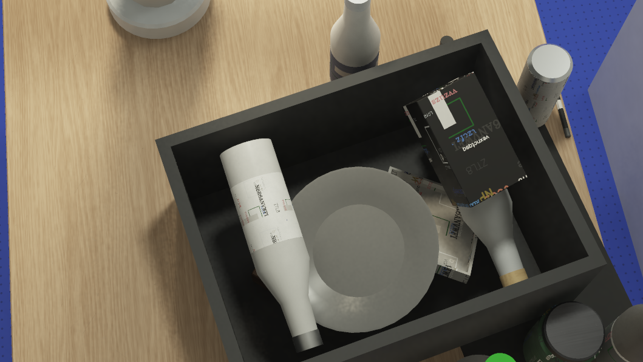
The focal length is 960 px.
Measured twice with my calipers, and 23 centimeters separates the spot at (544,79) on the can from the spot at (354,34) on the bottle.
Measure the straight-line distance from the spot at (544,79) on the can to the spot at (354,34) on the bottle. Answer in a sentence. In the real scene, the spot at (544,79) on the can and the spot at (354,34) on the bottle are separated by 23 centimeters, point to point.
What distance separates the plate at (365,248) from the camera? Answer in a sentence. Relative to the camera, the plate at (365,248) sits at a depth of 108.4 centimeters.
